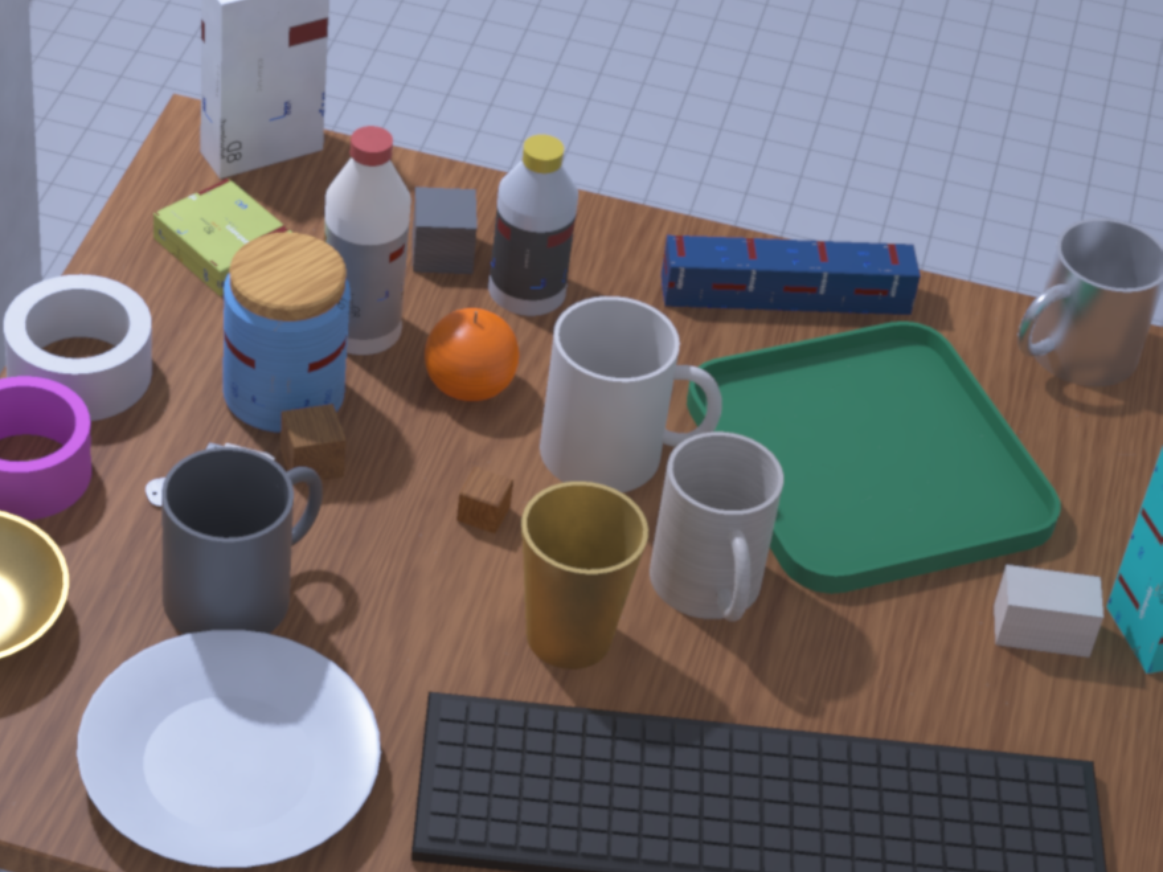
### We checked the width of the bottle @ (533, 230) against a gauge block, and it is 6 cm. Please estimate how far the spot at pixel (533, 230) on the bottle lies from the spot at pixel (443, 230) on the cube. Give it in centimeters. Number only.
9

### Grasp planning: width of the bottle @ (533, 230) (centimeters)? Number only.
6

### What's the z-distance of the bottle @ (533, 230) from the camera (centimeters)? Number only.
213

